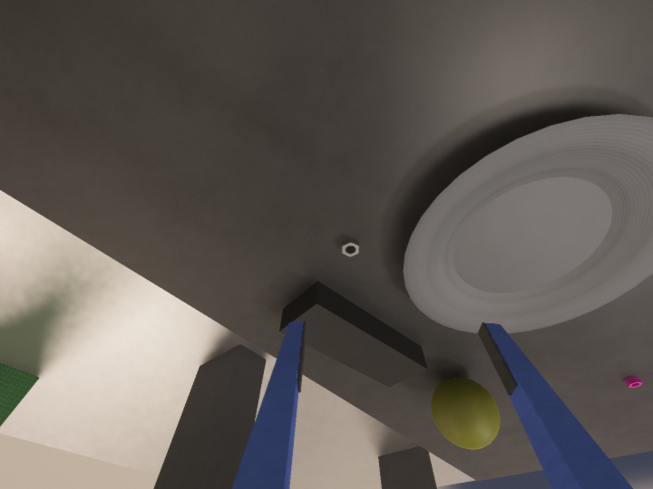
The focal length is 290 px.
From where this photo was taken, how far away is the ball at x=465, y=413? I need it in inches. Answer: About 12.1 inches.
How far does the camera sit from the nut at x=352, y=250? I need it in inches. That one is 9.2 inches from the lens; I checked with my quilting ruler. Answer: 9.2 inches from the camera.
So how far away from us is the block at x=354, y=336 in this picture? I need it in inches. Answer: 10.5 inches from the camera.
